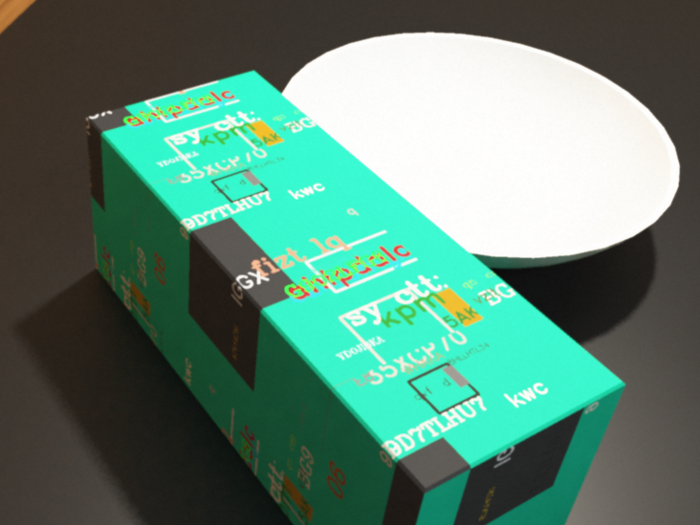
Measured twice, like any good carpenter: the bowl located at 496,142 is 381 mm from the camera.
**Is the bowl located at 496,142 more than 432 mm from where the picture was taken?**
No.

